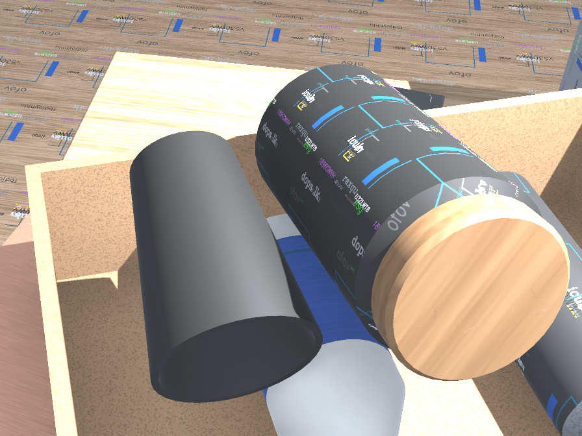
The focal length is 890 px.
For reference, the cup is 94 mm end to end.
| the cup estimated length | 94 mm |
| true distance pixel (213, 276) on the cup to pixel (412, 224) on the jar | 64 mm |
